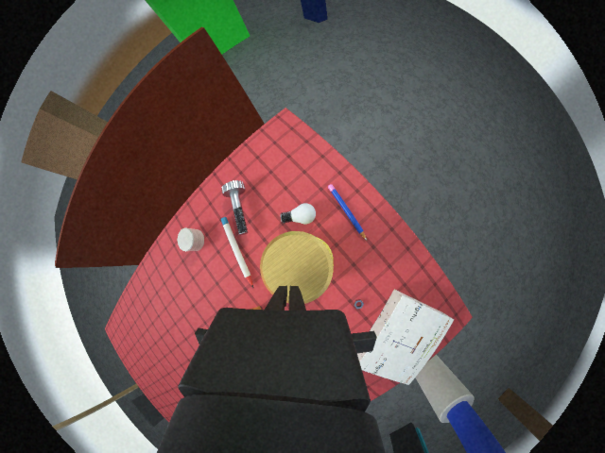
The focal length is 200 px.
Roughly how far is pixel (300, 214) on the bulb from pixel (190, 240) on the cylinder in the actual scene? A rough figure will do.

19 cm

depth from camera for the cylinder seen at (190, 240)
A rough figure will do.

30 cm

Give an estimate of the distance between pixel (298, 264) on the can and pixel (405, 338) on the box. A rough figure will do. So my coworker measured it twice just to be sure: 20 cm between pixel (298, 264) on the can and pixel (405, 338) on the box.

20 cm

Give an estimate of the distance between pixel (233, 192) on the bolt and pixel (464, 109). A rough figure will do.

179 cm

